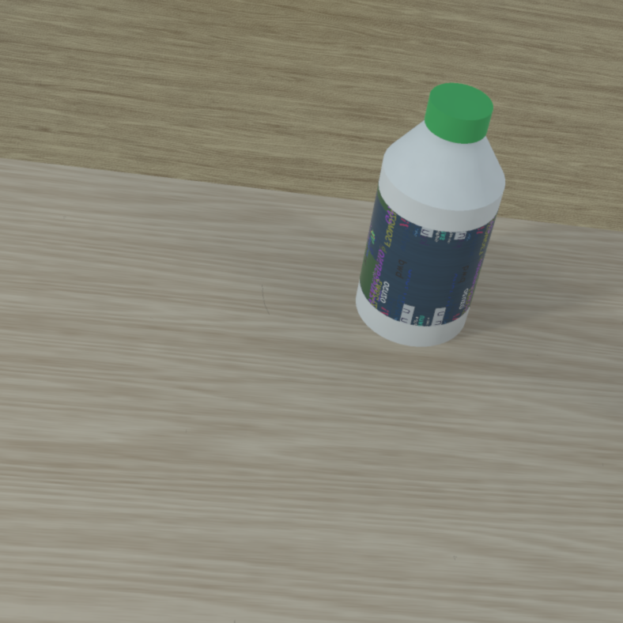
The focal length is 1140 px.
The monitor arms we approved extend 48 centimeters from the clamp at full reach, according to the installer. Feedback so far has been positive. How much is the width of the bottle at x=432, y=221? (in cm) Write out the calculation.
Distance ≈ 54.8 cm
Endpoints: (376, 198), (491, 230)
Apparent span = √((491 - 376)² + (230 - 198)²) = 119 px
Actual span = distance · apparent span / focal length = 54.8 · 119 / 1140 = 5.7 cm
